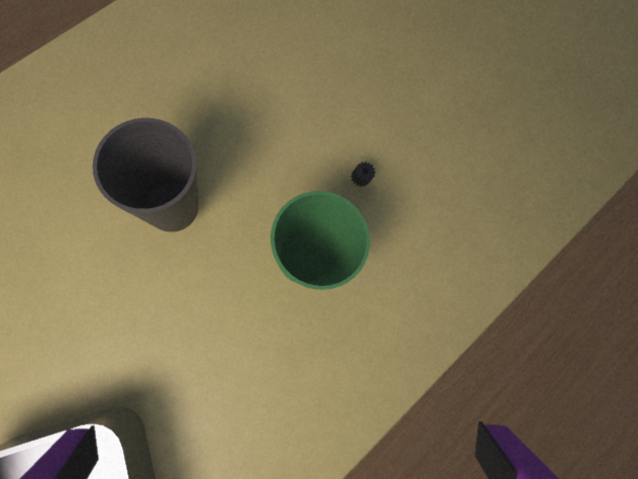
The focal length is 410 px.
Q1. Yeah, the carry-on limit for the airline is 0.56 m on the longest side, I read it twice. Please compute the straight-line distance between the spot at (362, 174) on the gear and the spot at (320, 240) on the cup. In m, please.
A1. approximately 0.078 m

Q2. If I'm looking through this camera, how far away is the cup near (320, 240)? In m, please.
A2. approximately 0.411 m

